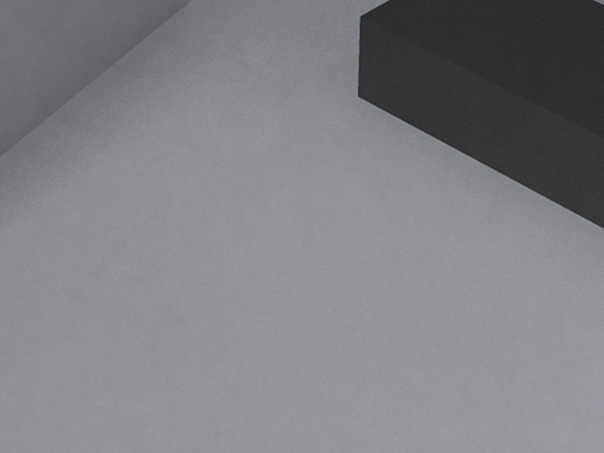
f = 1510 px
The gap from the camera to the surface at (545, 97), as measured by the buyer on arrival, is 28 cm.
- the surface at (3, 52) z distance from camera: 29 cm.
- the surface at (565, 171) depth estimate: 28 cm.
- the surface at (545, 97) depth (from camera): 28 cm.
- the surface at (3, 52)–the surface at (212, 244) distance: 5 cm.
